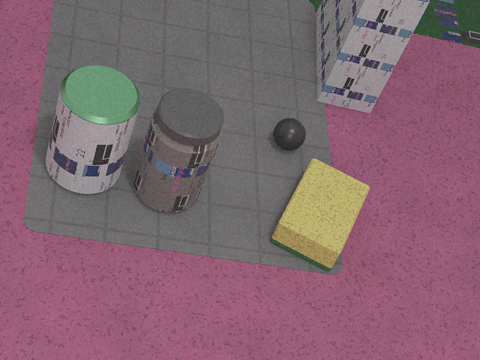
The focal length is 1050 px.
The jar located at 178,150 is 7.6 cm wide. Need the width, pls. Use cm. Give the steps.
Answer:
True size ≈ 7.6 cm (from the question)
Answer: 7.6 cm
